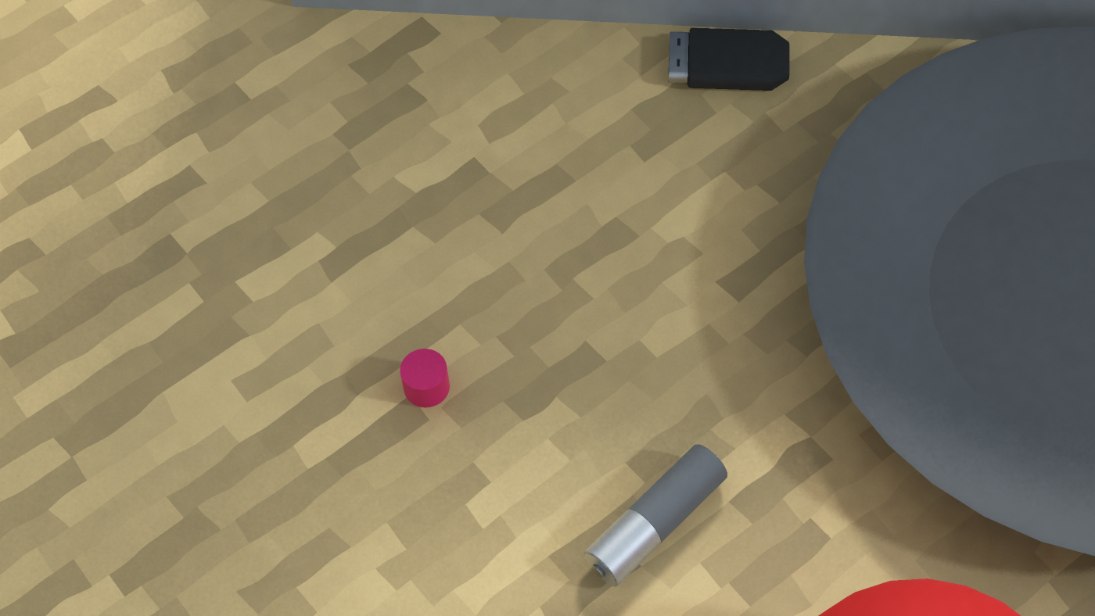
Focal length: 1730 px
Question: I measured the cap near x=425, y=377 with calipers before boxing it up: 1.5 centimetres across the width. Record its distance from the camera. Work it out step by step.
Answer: True size = 1.5 cm (as stated)
Edge pixels: (402, 381), (448, 374)
Size in the image = √((448 − 402)² + (381 − 374)²) = 47 px
Depth = focal length × true size / size in the image = 1730 × 1.5 / 47 = 55.2 cm
